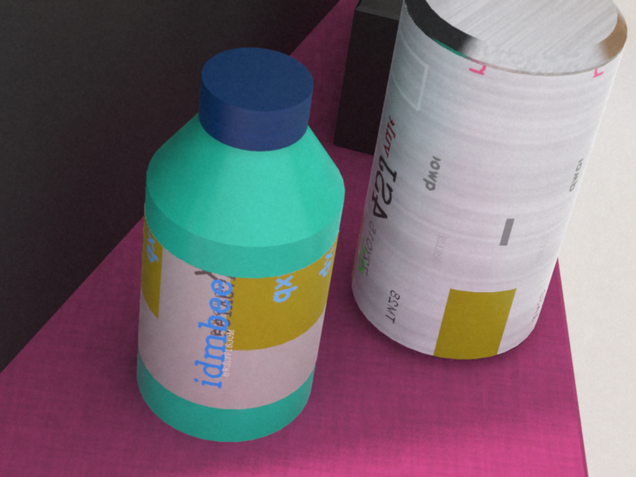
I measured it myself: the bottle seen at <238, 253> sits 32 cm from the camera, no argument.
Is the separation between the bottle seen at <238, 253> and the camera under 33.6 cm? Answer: yes
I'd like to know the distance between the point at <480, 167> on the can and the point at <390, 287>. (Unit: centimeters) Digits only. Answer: 5.5
